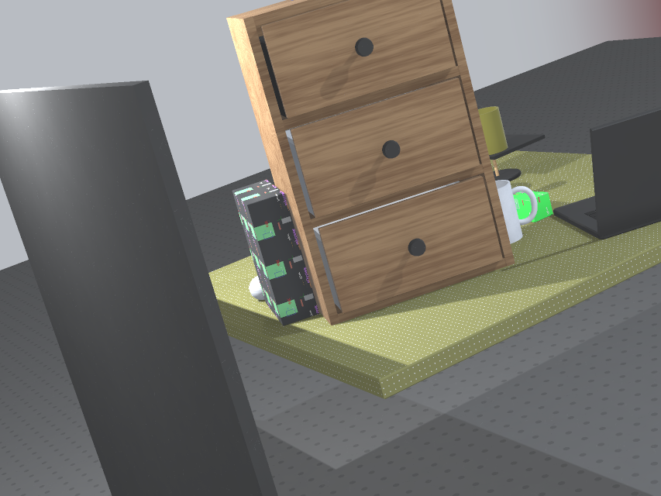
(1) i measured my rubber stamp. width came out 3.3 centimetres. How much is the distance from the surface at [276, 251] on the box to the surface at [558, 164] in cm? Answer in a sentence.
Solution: As the crow flies, the surface at [276, 251] on the box to the surface at [558, 164] is 80 centimetres.
